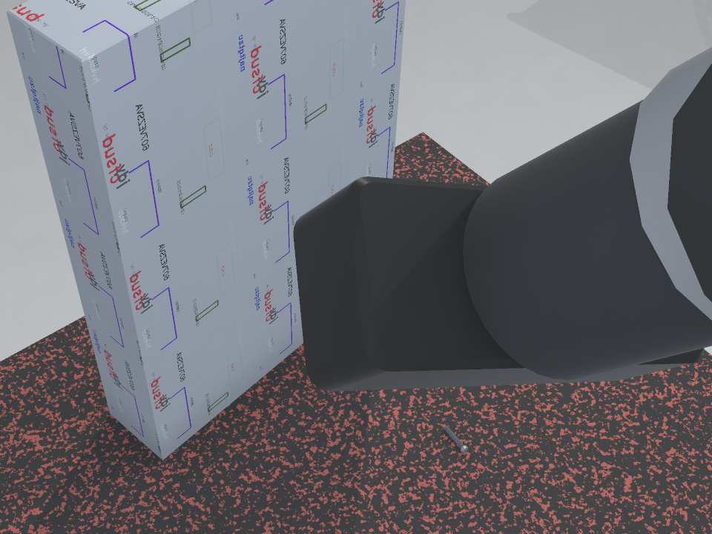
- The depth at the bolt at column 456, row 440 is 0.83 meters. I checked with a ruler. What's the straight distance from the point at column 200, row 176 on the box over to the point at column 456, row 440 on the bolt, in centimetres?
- The distance from the point at column 200, row 176 on the box to the point at column 456, row 440 on the bolt is 31.3 cm.
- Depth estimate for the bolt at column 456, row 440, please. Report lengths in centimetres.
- Seen from the camera, the bolt at column 456, row 440 lies at a depth of 83 cm.
